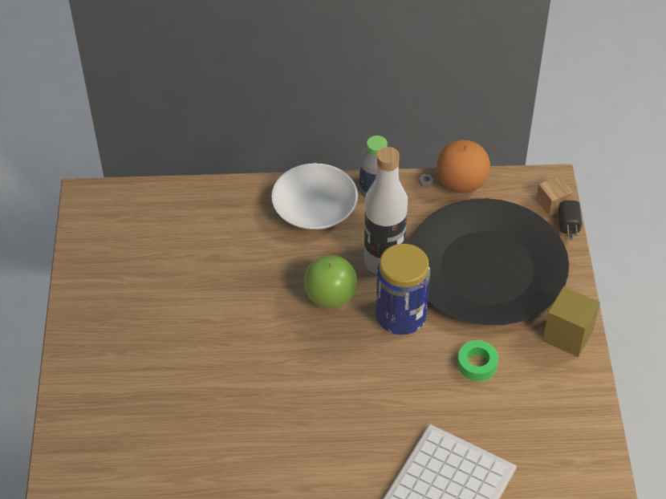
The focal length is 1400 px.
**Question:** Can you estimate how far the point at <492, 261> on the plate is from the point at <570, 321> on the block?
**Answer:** 0.19 m

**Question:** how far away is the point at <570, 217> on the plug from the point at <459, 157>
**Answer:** 0.19 m

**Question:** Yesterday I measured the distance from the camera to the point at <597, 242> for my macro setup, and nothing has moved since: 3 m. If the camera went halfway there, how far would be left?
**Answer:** 1.5 m

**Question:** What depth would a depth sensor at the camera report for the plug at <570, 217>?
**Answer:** 2.07 m

